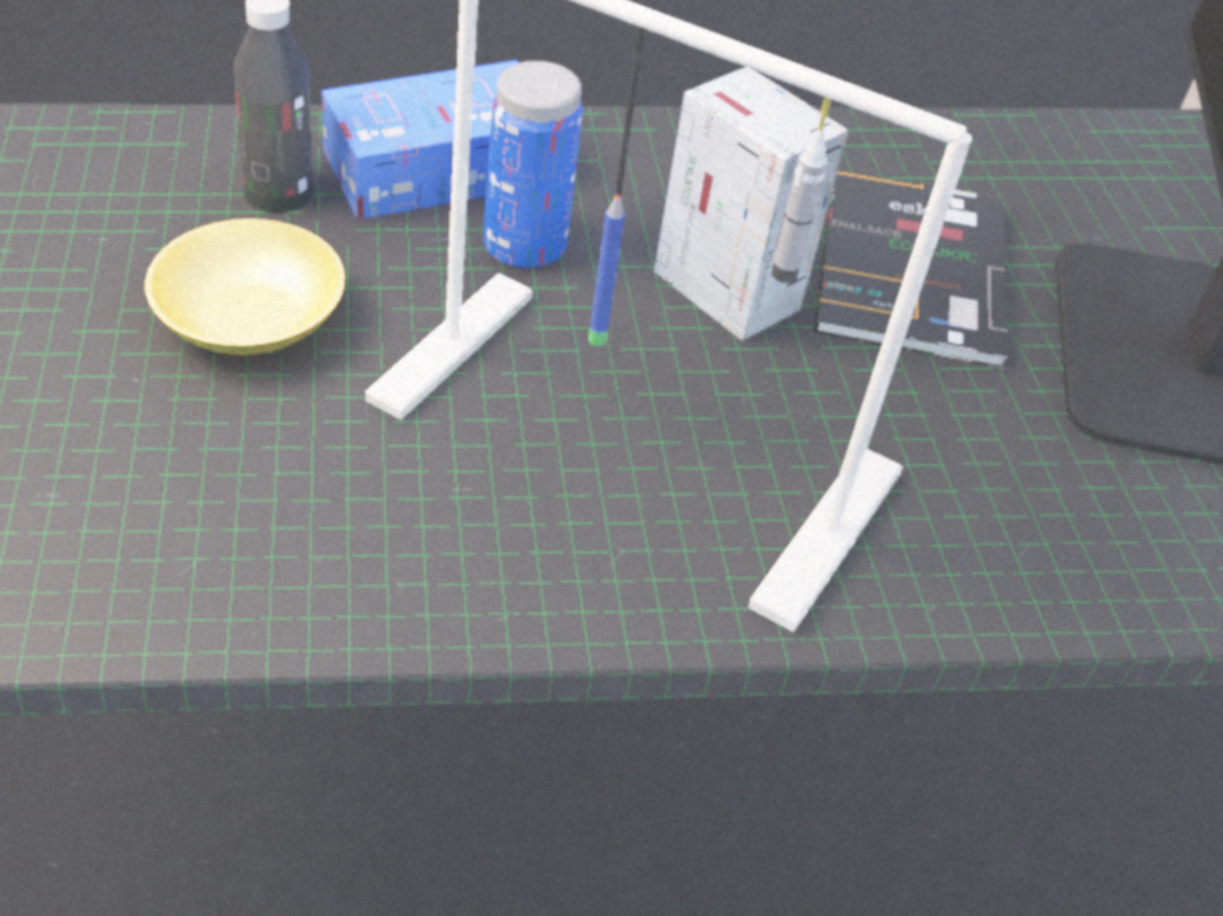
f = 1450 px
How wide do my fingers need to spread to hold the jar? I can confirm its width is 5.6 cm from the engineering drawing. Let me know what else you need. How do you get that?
Real size: about 5.6 cm (given)
So the width is 5.6 cm.
